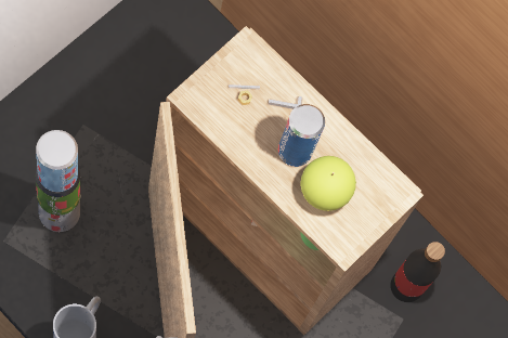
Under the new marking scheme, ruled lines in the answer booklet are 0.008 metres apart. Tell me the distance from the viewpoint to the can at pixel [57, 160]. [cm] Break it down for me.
Physical span ≈ 6.3 cm
Endpoints: (37, 160), (77, 160)
Apparent span = 77 - 37 = 40 px
Focal length ≈ 1550 px
Distance = focal length · physical span / apparent span = 1550 · 6.3 / 40 = 244.1 cm
